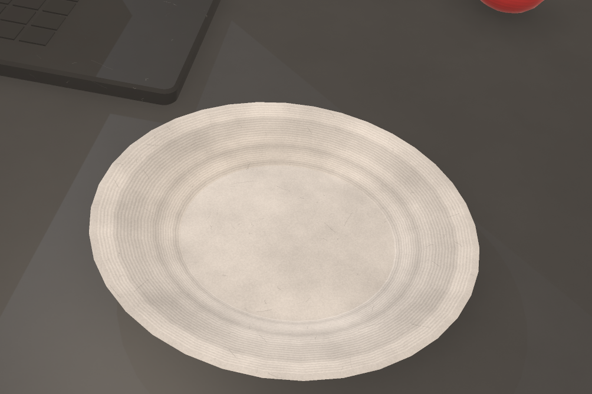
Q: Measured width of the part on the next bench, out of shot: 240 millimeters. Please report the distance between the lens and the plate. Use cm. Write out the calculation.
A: True size: about 19.3 cm
Edge pixels: (90, 226), (479, 256)
Size in pixels = sqrt((479 - 90)^2 + (256 - 226)^2) = 390 px
Focal length: about 780 px
Depth = focal length * true size / size in pixels = 780 * 19.3 / 390 = 38.6 cm
